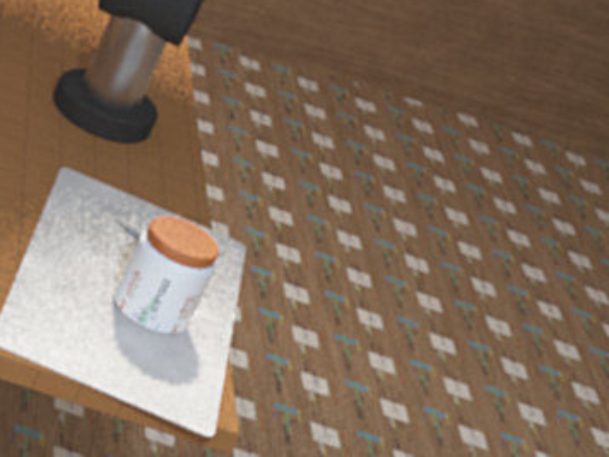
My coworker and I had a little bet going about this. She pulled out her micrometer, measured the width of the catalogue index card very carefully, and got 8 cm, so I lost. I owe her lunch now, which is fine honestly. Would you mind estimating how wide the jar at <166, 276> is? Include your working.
Depth ~ 210.2 cm
Opposite edges: (130, 258), (203, 292)
Apparent span = sqrt((203 - 130)**2 + (292 - 258)**2) = 81 px
Focal length ~ 1920 px
Physical span = depth * apparent span / focal length = 210.2 * 81 / 1920 = 8.9 cm
